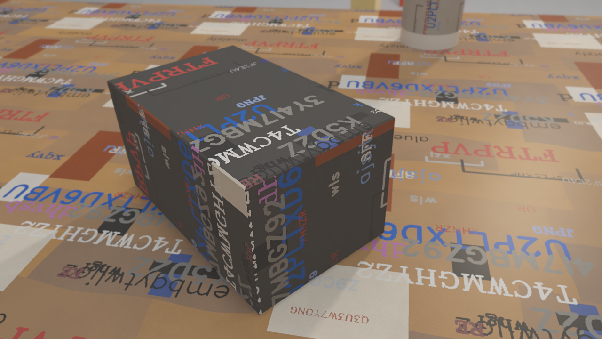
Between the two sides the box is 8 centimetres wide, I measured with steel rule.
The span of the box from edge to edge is 8 centimetres.
